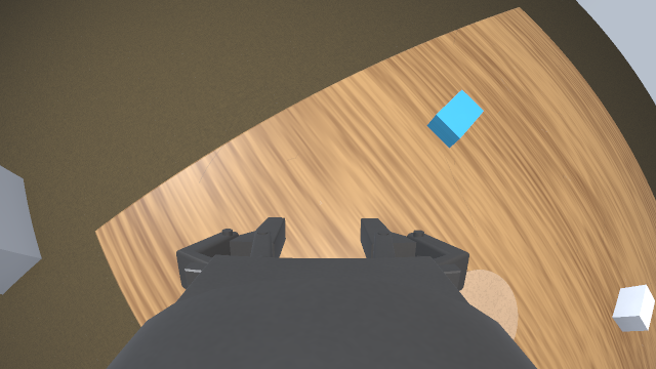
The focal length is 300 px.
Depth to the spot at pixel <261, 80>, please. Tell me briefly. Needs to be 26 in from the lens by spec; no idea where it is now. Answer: Its depth is about 48.4 in.
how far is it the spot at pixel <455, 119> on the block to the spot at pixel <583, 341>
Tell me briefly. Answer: ~11.9 in
